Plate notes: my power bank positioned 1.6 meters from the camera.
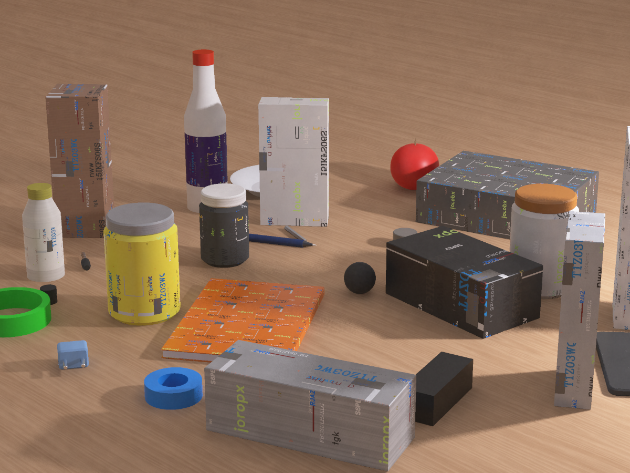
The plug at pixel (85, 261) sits 1.8 meters from the camera.
